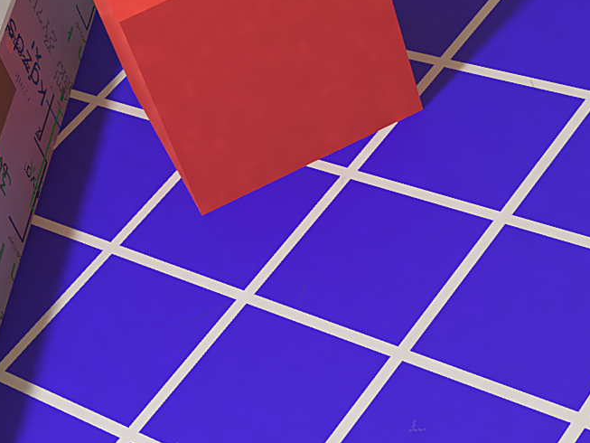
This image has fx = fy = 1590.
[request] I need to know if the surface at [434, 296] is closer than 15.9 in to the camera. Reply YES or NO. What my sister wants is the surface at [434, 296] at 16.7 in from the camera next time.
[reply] YES.
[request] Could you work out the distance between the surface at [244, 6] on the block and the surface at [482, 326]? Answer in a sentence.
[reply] The Euclidean distance from the surface at [244, 6] on the block to the surface at [482, 326] measures 3.4 in.
